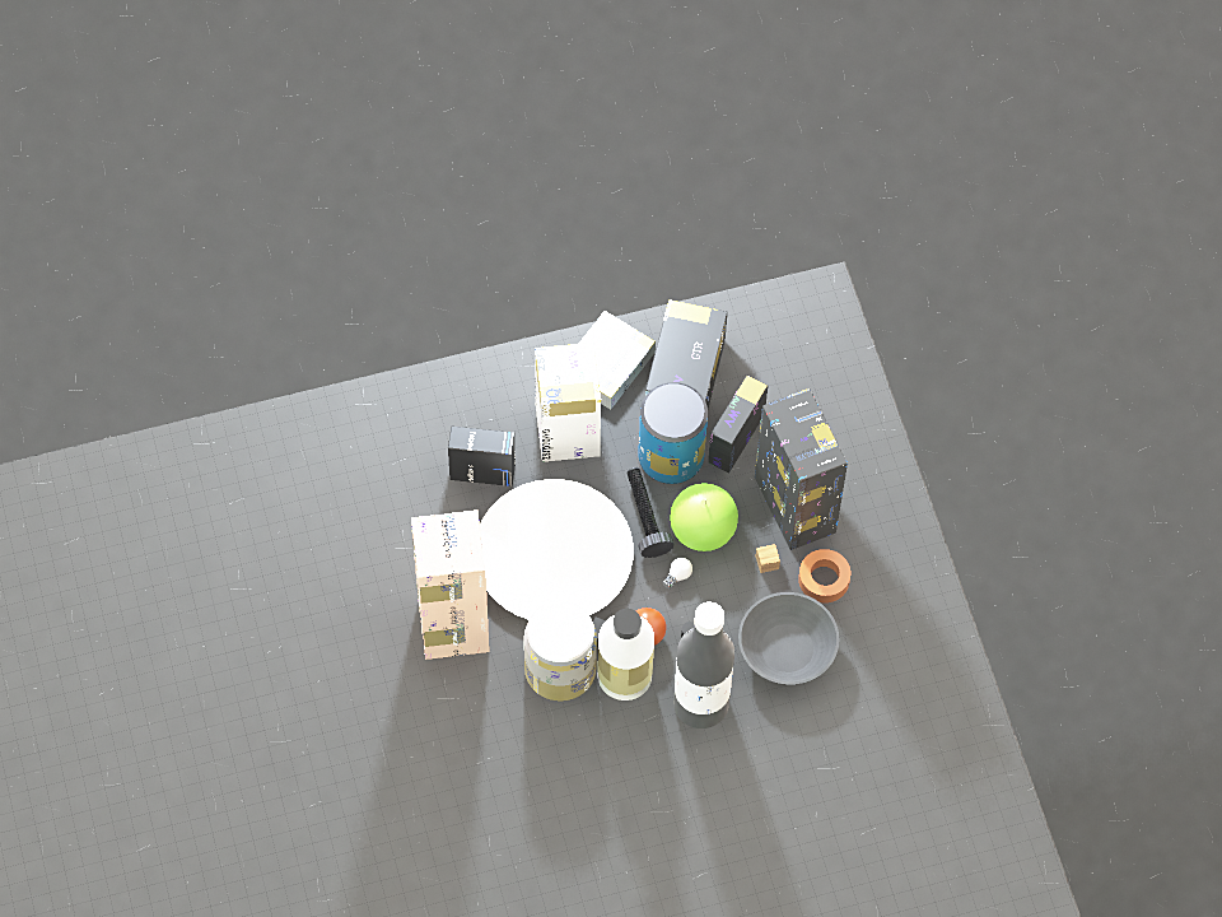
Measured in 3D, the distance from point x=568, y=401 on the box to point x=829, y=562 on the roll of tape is 0.34 m.
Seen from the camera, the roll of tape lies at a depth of 3.73 m.
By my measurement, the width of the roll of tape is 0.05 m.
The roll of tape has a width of 0.05 m.
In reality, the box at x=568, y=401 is 0.06 m wide.
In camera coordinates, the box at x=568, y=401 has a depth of 3.37 m.
